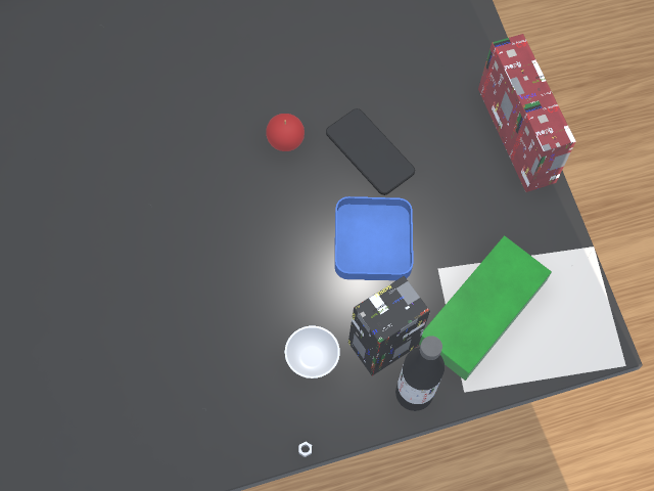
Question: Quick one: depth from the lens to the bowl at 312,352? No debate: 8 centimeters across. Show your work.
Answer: Actual size = 8.0 cm (from the question)
Edge pixels: (285, 352), (339, 352)
Size in the image = 339 − 285 = 54 px
Focal length ≈ 1150 px
Distance = focal length × actual size ÷ size in the image = 1150 × 8.0 ÷ 54 = 170.4 cm
